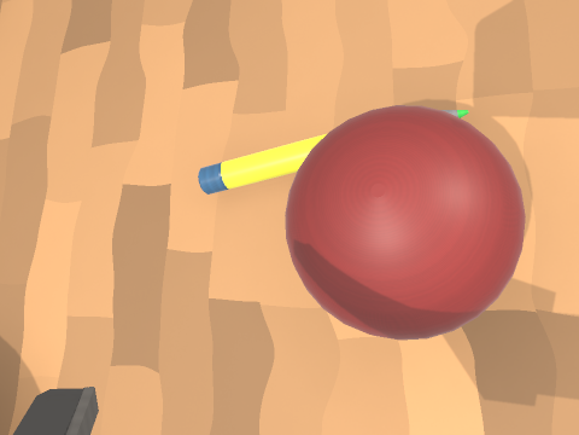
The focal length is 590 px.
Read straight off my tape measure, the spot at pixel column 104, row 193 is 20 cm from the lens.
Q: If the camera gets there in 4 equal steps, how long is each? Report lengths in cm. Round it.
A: 5
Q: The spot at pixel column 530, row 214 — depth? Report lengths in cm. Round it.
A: 15
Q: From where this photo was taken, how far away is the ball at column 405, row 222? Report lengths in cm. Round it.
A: 11
